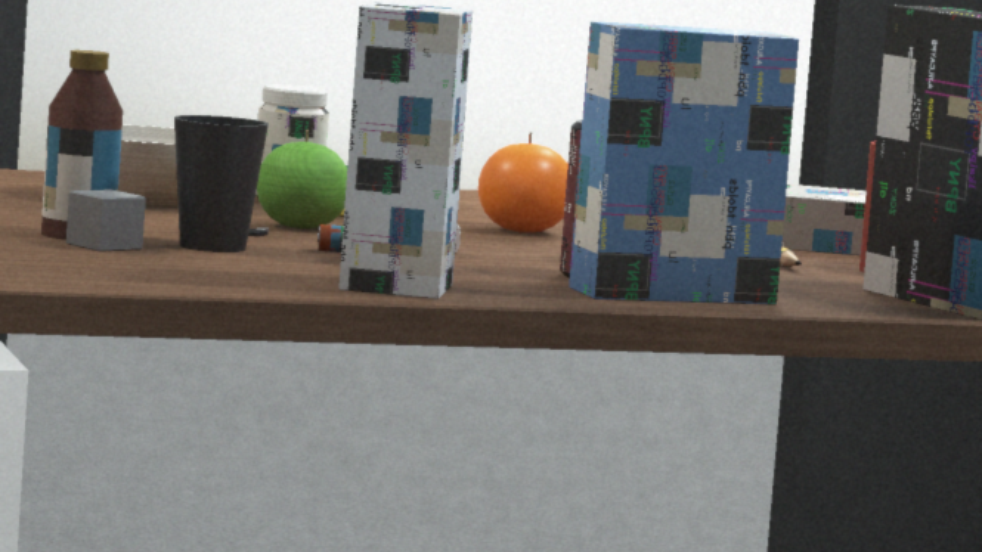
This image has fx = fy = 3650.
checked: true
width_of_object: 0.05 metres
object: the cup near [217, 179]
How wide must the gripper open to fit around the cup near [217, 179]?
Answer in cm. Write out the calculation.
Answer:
True size ≈ 5.0 cm (as stated)
No estimate is needed, so the answer is 5.0 cm.
